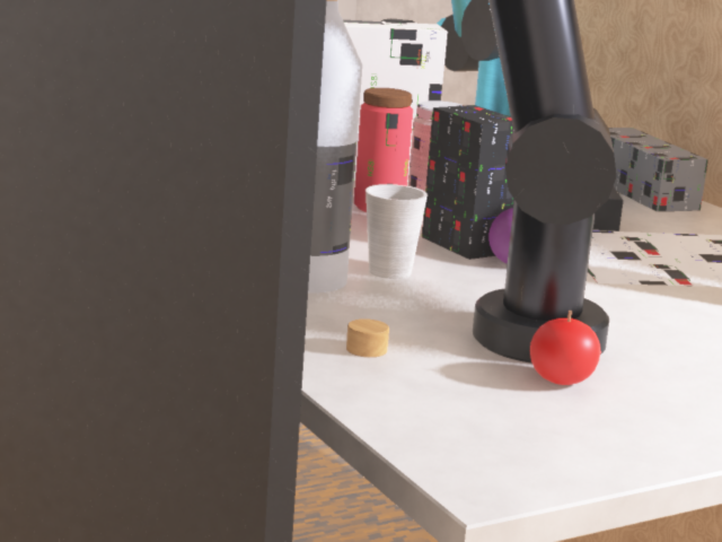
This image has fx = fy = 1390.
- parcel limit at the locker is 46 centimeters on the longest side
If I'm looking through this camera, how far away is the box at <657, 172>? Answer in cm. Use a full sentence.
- The distance from the camera to the box at <657, 172> is 185.6 centimeters.
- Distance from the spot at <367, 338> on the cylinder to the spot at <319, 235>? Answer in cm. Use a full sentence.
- The straight-line distance between the spot at <367, 338> on the cylinder and the spot at <319, 235> is 18.6 centimeters.
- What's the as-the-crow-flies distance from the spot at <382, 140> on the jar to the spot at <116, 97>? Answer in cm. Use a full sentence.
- The Euclidean distance from the spot at <382, 140> on the jar to the spot at <116, 97> measures 69.7 centimeters.
